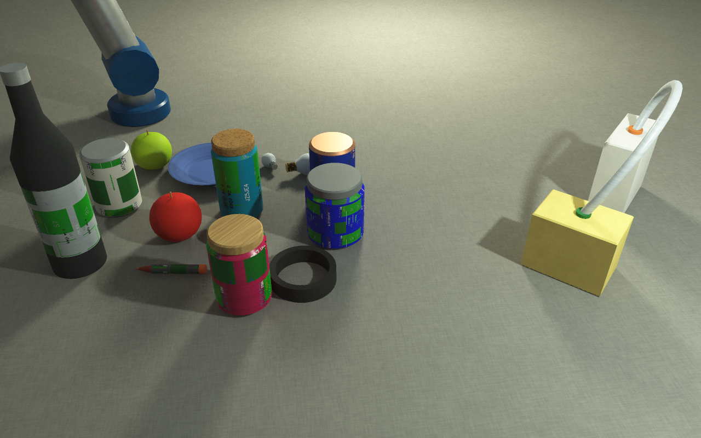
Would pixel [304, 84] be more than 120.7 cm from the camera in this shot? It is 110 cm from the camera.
No.
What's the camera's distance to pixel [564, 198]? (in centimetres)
~67.5 cm.
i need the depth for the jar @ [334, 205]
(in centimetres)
~67.5 cm.
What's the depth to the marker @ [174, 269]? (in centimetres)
~67.6 cm.
